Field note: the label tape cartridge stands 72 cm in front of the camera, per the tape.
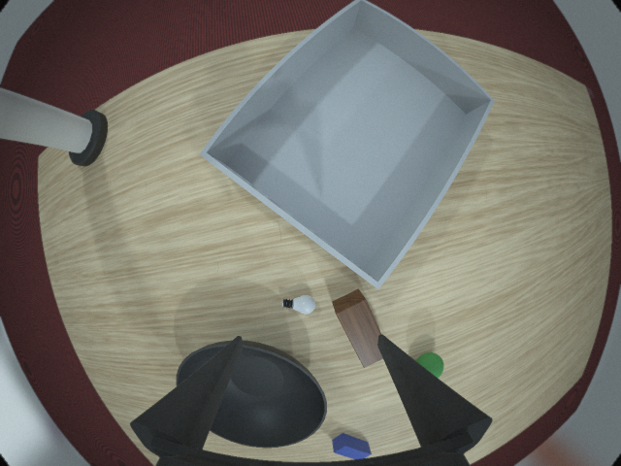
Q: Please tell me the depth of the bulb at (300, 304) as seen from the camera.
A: 25 cm
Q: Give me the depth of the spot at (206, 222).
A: 26 cm
